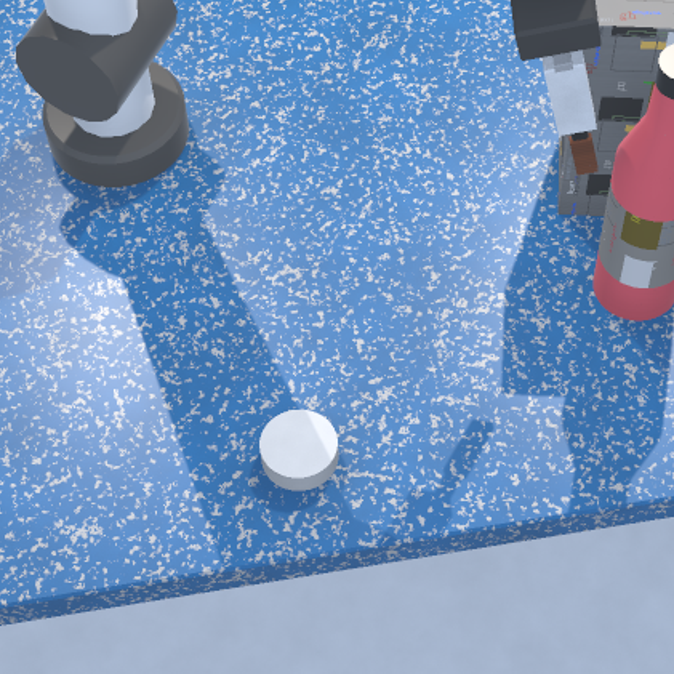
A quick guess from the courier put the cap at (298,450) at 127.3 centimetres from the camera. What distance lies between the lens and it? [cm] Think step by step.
True size ≈ 5.0 cm
Edges: (260, 450), (337, 450)
Apparent size = 337 - 260 = 77 px
Focal length ≈ 1620 px
Depth = focal length × true size / apparent size = 1620 × 5.0 / 77 = 105.2 cm
